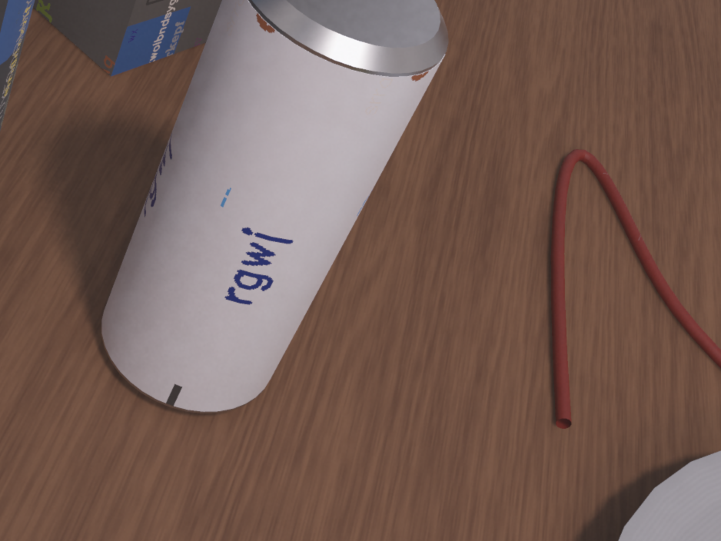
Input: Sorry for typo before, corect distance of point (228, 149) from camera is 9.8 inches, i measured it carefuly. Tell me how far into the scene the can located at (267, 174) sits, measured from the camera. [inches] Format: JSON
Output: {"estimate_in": 9.8}
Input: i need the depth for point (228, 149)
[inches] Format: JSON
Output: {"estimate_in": 9.8}
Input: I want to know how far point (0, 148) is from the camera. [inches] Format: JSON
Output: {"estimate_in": 13.4}
